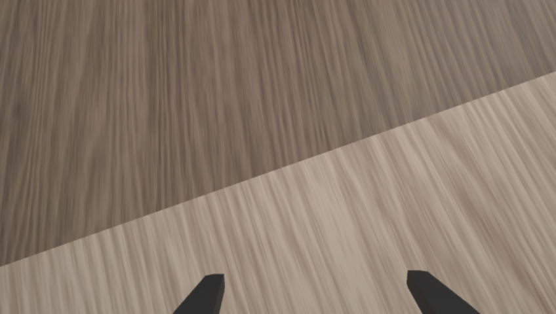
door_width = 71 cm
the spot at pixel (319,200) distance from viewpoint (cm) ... 18.1
